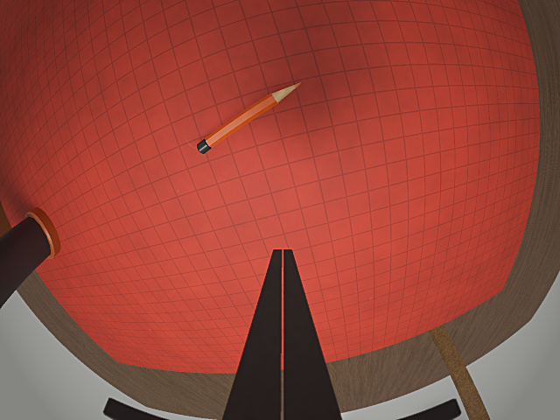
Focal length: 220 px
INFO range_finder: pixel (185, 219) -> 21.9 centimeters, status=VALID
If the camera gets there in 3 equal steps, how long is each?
7.3 centimeters
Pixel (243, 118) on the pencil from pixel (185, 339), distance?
approx. 35.4 centimeters
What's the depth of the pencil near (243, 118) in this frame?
approx. 17 centimeters
